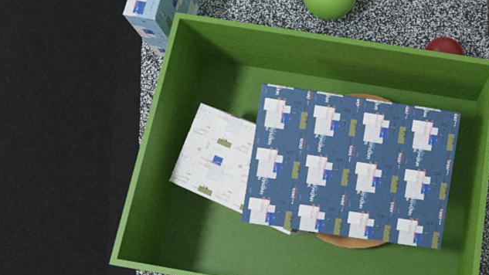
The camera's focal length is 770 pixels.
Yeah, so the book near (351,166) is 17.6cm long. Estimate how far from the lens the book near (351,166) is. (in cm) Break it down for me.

Physical span = 17.6 cm (given)
Edge pixels: (251, 152), (449, 181)
Span in pixels = √((449 - 251)² + (181 - 152)²) = 200 px
Depth = focal length × physical span / span in pixels = 770 × 17.6 / 200 = 67.8 cm
